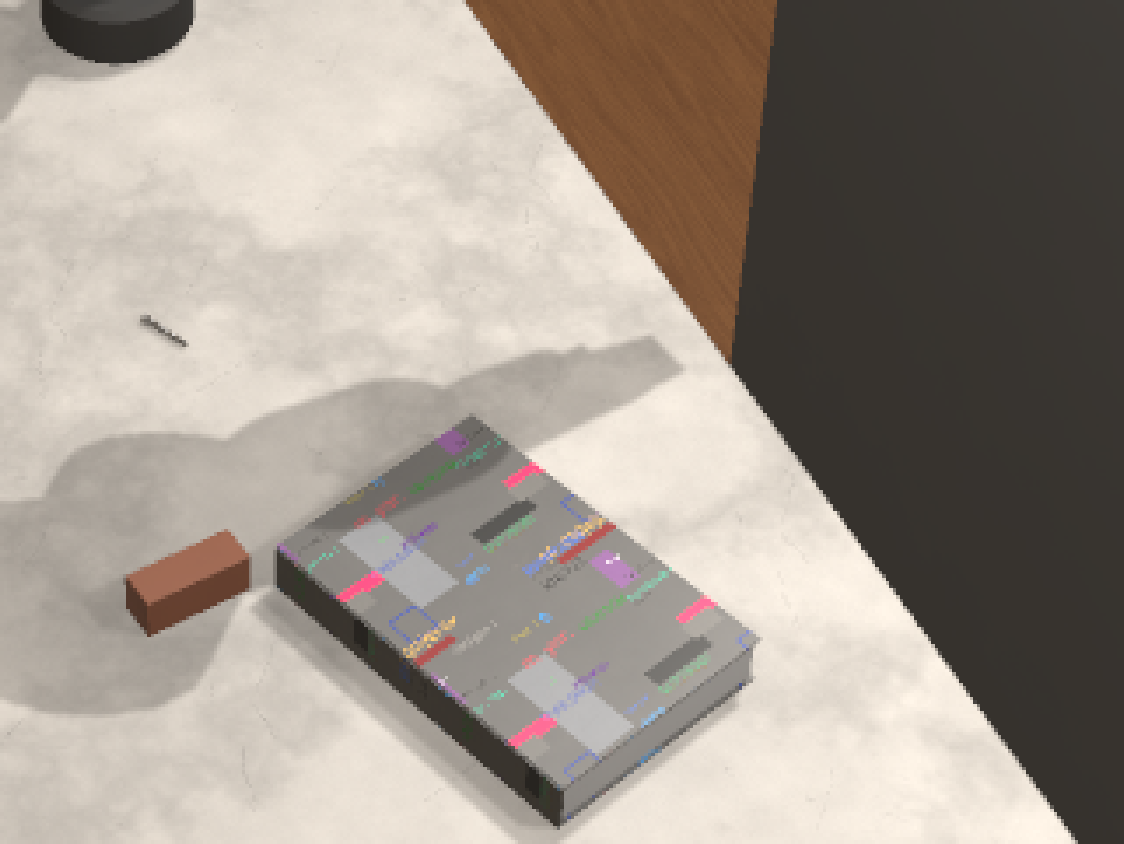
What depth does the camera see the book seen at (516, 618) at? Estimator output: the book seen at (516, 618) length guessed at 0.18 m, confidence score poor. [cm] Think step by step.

Physical size ≈ 17.4 cm
Edges: (369, 486), (667, 741)
Apparent size = √((667 − 369)² + (741 − 486)²) = 392 px
Focal length ≈ 3380 px
Distance from the camera = focal length × physical size ÷ apparent size = 3380 × 17.4 ÷ 392 = 150.0 cm
